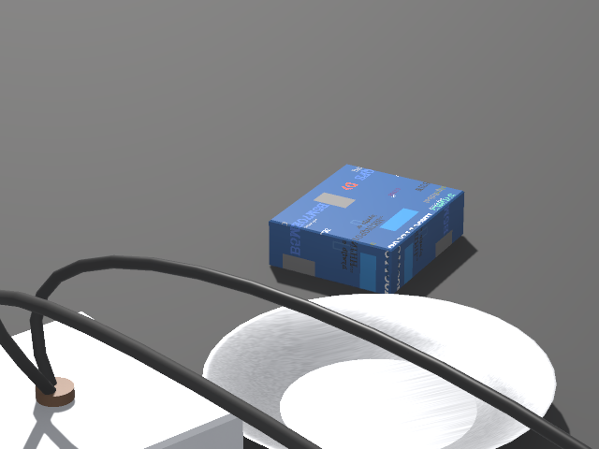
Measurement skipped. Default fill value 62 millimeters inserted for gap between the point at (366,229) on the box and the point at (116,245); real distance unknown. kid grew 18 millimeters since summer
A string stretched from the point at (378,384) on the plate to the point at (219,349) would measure 75 millimeters.
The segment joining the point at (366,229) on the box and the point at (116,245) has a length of 138 millimeters.
